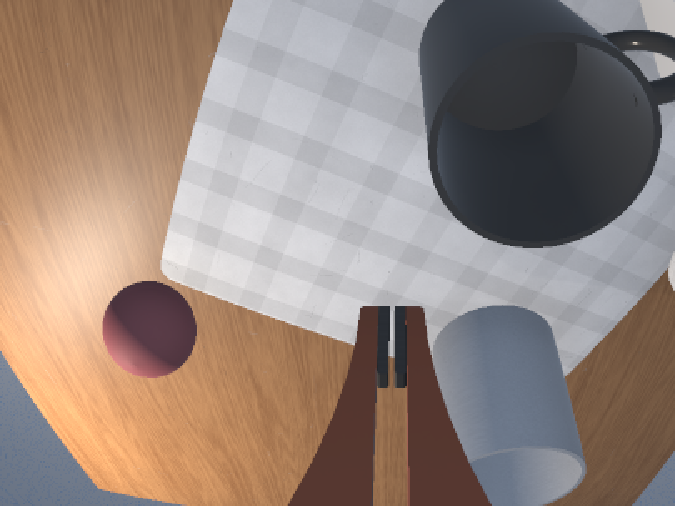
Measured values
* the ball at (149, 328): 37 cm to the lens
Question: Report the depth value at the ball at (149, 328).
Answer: 37 cm.

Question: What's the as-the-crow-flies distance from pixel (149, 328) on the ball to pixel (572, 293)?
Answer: 31.8 cm.

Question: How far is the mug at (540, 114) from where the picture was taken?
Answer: 30 cm.

